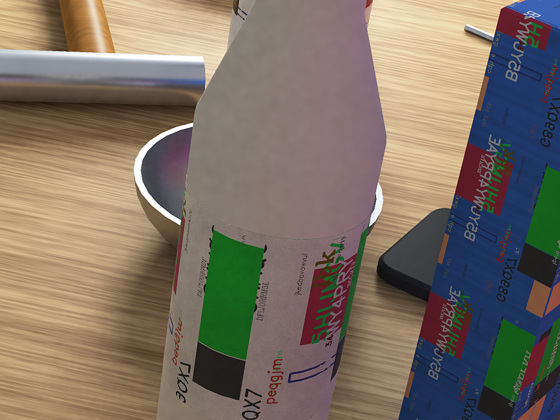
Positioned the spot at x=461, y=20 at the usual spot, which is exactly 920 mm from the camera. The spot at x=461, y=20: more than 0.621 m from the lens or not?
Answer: yes
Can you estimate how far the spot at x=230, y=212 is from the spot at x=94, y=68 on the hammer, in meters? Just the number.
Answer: 0.323
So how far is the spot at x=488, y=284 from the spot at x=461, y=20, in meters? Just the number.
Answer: 0.478
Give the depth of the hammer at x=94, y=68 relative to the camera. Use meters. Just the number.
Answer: 0.72
